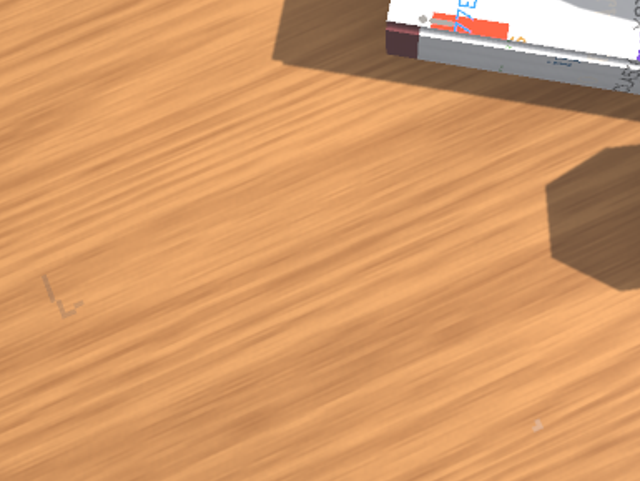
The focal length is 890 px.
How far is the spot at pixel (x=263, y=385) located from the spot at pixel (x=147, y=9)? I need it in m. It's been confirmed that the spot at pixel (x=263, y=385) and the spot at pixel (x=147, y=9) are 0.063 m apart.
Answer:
0.063 m
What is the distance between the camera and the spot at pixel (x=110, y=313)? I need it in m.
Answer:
0.134 m
